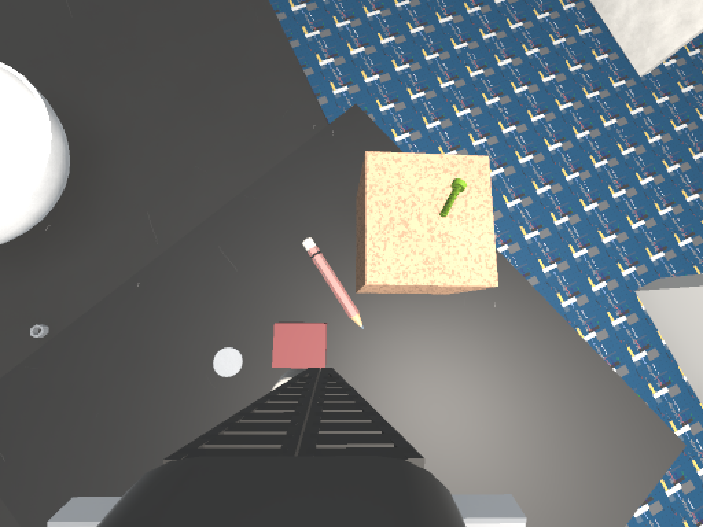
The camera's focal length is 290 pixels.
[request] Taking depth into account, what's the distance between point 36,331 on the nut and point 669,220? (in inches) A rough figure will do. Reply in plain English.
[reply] Between point 36,331 on the nut and point 669,220, the distance is 76 inches.
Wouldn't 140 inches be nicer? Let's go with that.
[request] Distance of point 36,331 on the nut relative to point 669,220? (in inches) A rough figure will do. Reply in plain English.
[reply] A string stretched from point 36,331 on the nut to point 669,220 would measure 76 inches.
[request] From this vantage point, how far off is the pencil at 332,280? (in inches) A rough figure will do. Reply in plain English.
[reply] The range from the camera to the pencil at 332,280 is 10 inches.
